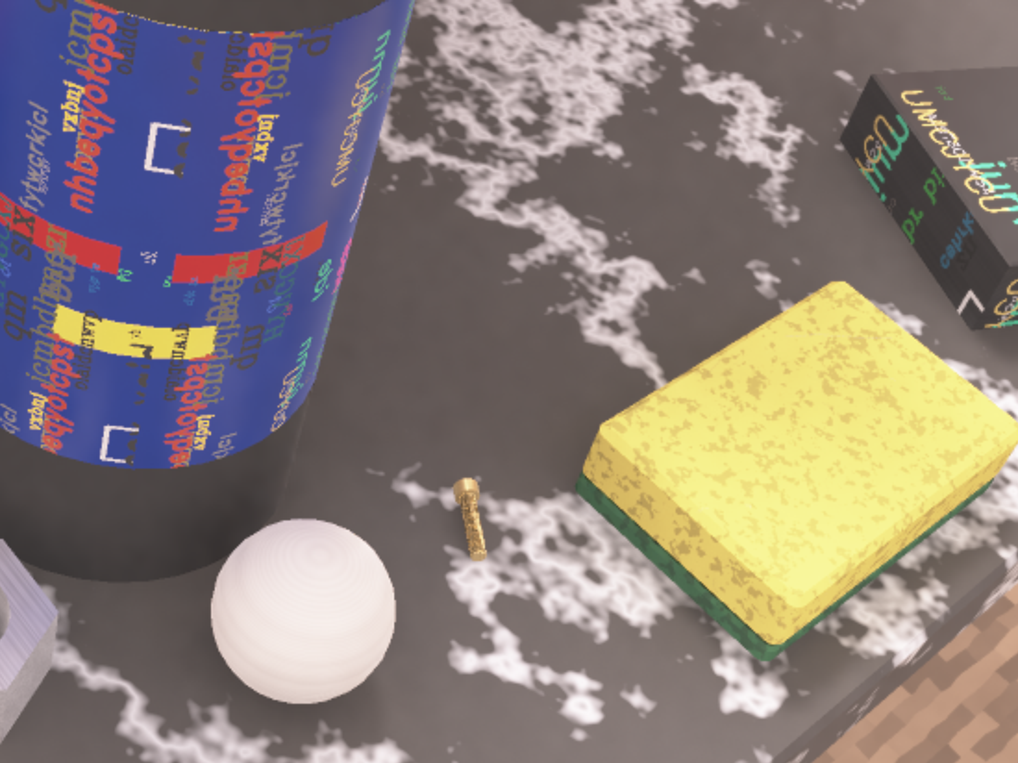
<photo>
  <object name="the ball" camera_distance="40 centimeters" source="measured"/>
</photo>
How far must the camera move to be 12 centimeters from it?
28 centimeters
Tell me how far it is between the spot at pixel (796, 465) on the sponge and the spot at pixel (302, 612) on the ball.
14.1 centimeters
